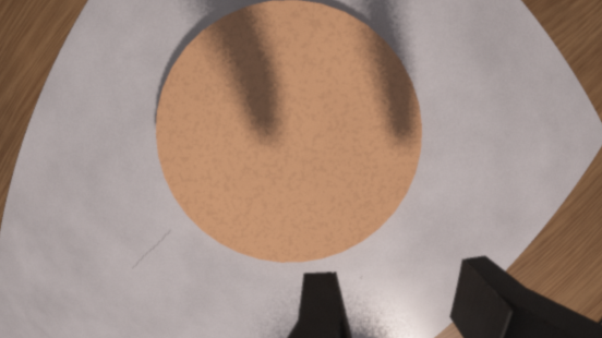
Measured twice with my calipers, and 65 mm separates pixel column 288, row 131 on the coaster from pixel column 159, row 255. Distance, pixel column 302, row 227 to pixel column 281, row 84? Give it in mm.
It comes to 43 mm.
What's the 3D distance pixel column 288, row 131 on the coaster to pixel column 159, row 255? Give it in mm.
65 mm, going by the figure you gave.
